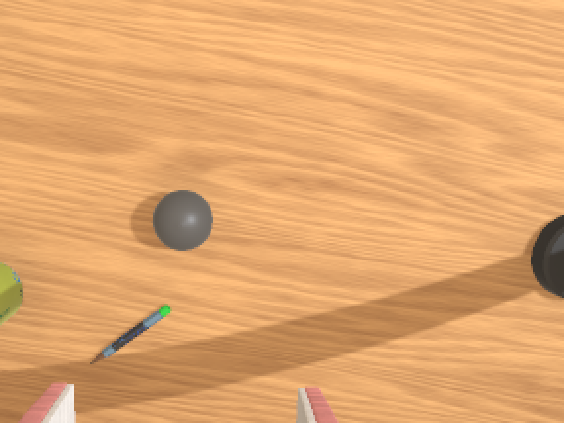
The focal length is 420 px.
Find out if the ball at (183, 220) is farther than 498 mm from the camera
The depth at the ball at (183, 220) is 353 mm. No.
